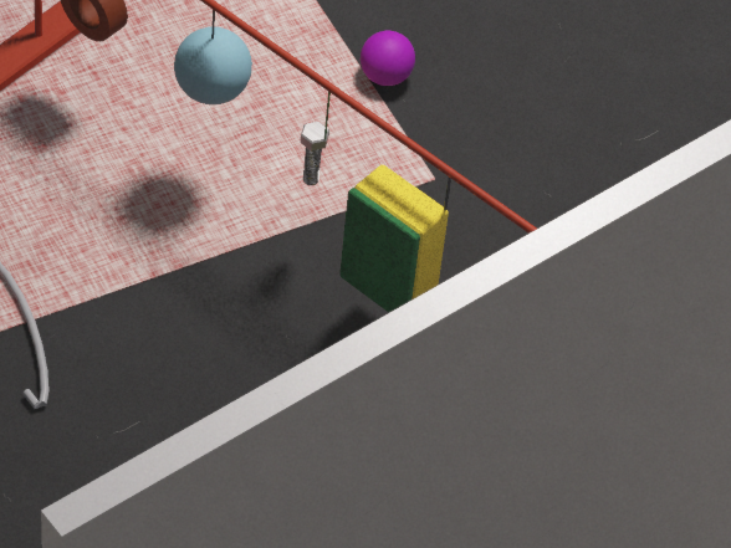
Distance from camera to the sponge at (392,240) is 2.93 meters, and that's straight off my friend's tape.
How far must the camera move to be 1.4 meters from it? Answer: 1.53 meters.
